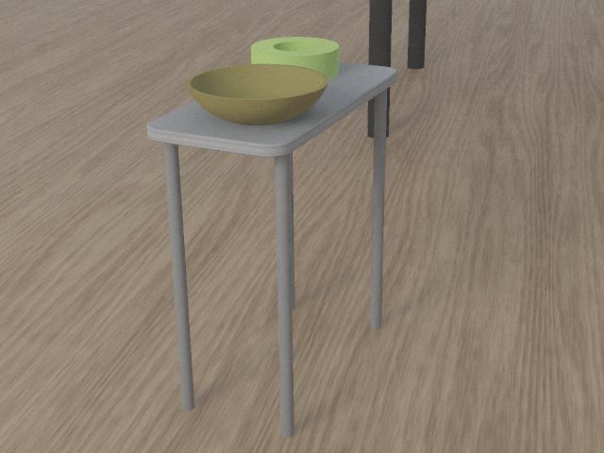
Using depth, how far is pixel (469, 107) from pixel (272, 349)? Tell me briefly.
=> Looks like 72.7 cm.
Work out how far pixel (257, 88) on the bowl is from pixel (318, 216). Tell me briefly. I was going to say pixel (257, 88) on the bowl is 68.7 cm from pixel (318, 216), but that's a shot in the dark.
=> Somewhere around 38.6 cm.
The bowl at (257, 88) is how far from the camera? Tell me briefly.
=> Maybe 63.4 cm.
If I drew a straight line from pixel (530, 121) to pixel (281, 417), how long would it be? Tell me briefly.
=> Estimated: 79.1 cm.
